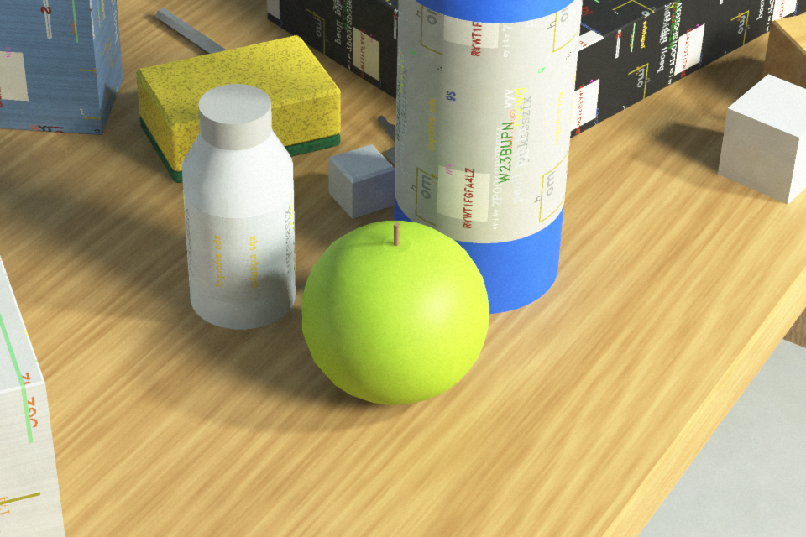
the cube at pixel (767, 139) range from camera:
35.7 inches
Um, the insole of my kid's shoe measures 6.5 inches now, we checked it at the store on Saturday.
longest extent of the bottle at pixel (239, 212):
4.3 inches
